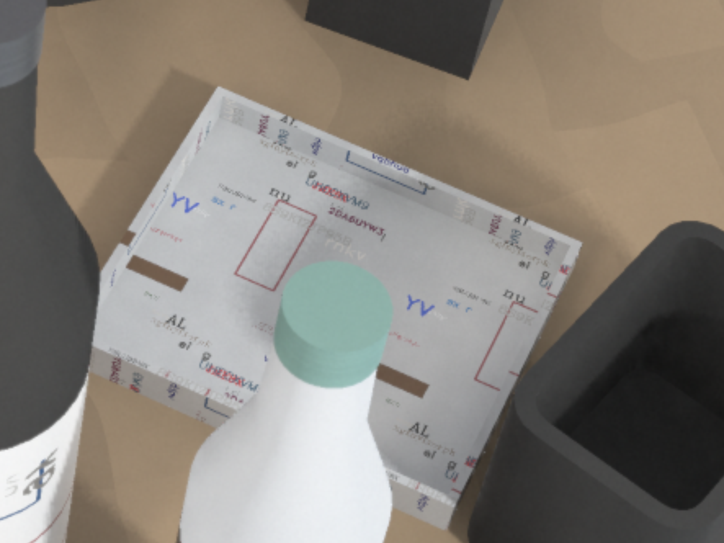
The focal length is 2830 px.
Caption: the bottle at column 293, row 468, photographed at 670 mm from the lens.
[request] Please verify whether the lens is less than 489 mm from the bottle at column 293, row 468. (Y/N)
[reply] N
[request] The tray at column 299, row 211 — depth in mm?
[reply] The camera is 905 mm from the tray at column 299, row 211.
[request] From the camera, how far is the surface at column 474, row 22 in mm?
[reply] The depth is 931 mm.
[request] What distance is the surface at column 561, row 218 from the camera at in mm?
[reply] The camera is 924 mm from the surface at column 561, row 218.
